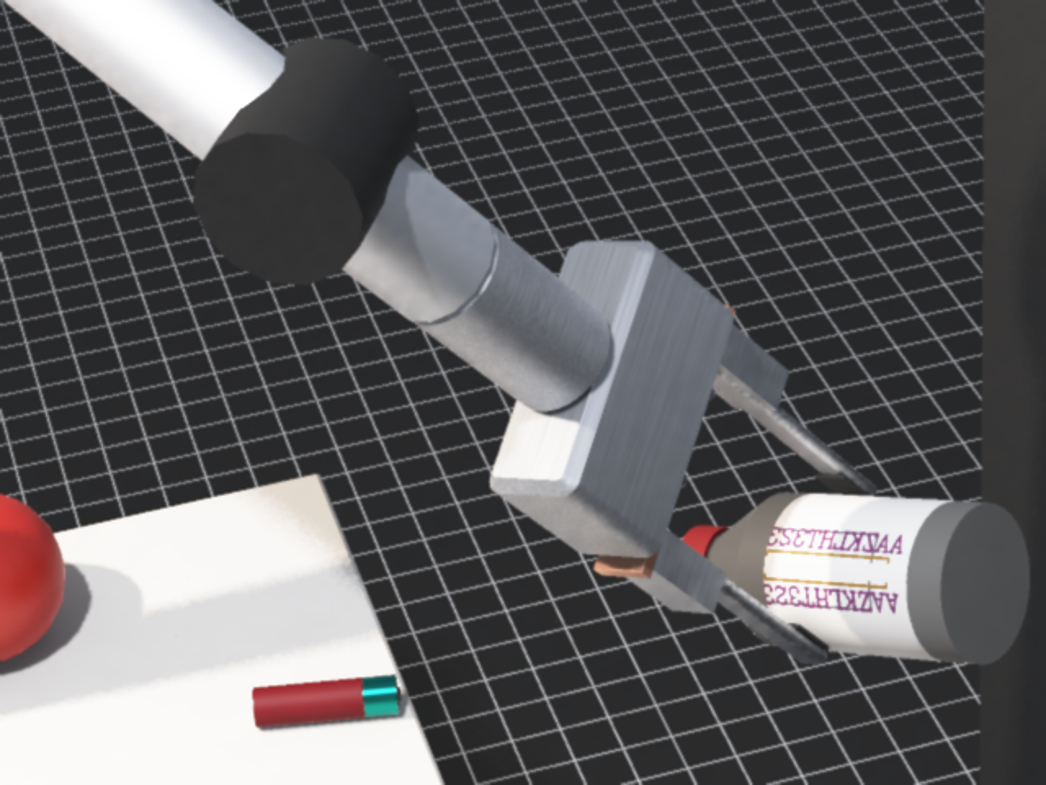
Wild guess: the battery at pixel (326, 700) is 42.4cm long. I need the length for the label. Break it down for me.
Distance from the camera: about 145.0 cm
Endpoints: (252, 707), (398, 693)
Size in pixels = sqrt((398 - 252)^2 + (707 - 693)^2) = 147 px
Focal length: about 3250 px
Physical size = distance from the camera * size in pixels / focal length = 145.0 * 147 / 3250 = 6.6 cm
